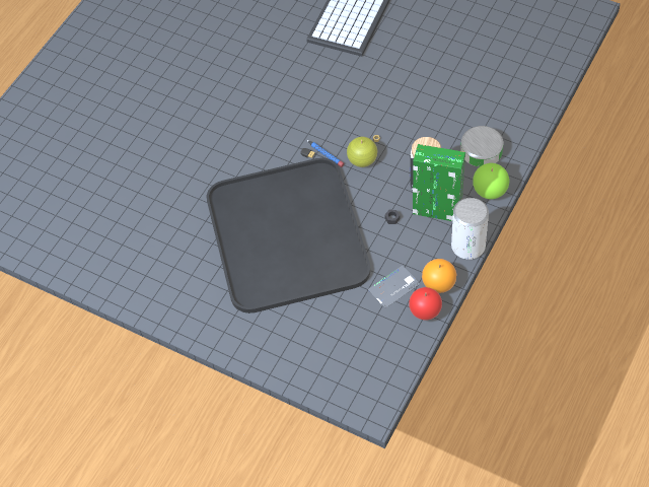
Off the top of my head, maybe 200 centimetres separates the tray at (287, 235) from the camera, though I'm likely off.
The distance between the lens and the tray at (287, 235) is 246 centimetres.
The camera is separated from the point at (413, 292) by 233 centimetres.
